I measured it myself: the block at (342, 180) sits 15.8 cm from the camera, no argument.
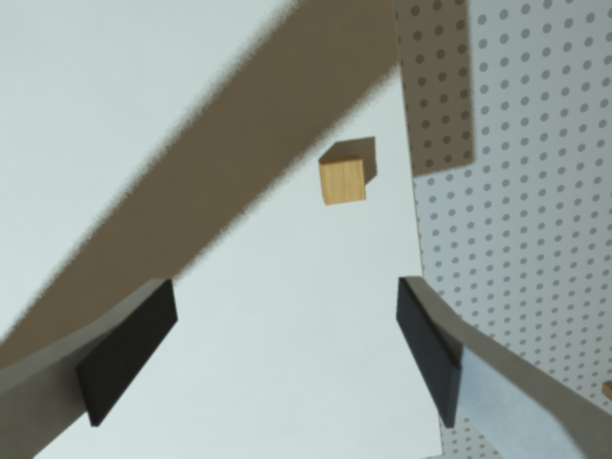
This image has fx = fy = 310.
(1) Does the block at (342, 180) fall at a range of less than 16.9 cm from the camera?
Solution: yes
